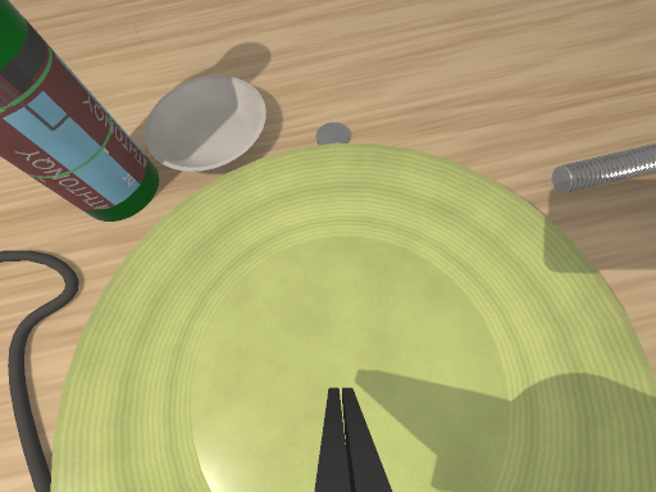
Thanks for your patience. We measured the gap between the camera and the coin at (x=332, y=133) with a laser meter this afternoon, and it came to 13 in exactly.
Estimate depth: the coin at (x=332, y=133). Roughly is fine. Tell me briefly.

In camera coordinates, the coin at (x=332, y=133) has a depth of 13 in.

